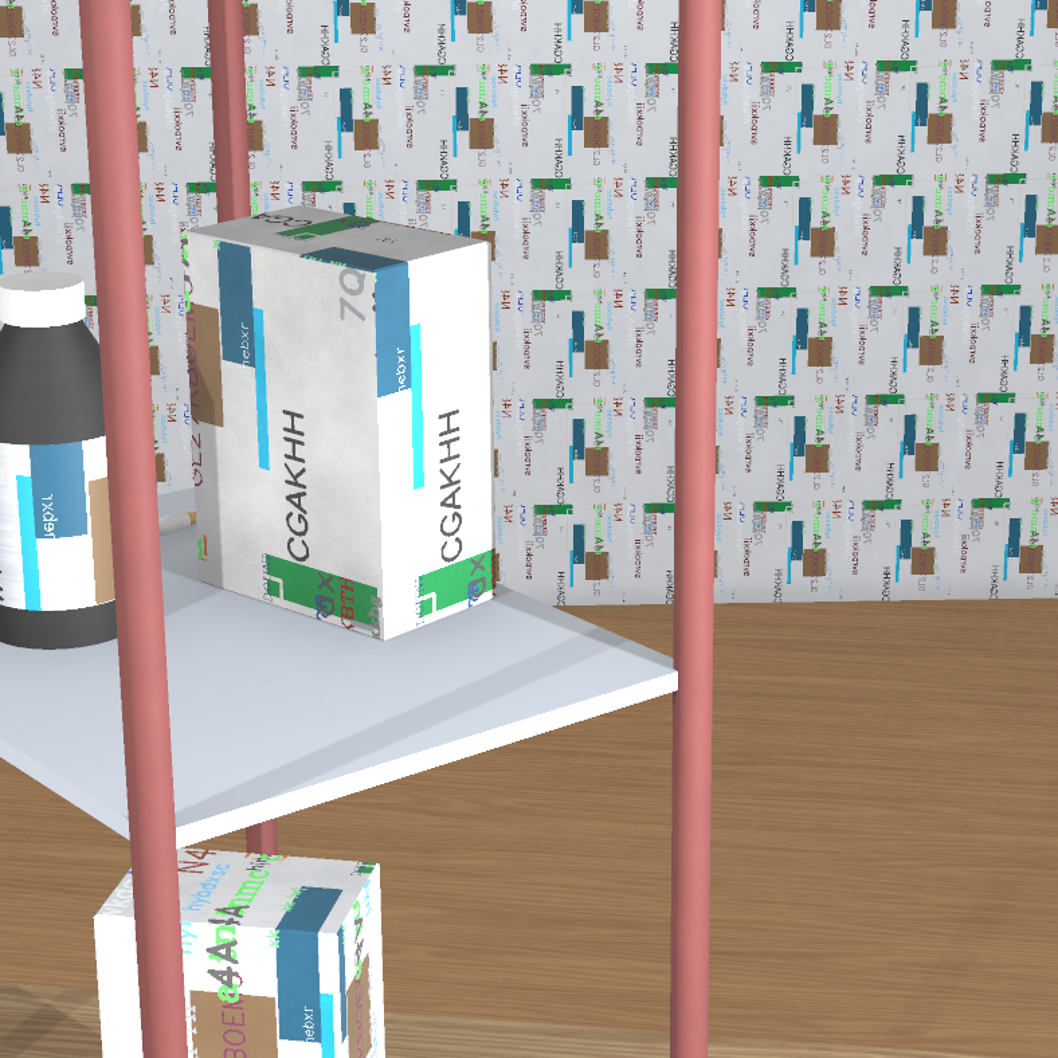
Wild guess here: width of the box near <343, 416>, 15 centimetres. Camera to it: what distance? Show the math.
Real span ≈ 11.6 cm
Edge pixels: (192, 425), (493, 419)
Span in pixels = sqrt((493 - 192)^2 + (425 - 419)^2) = 301 px
Focal length ≈ 2750 px
Distance = focal length * real span / span in pixels = 2750 * 11.6 / 301 = 106.0 cm
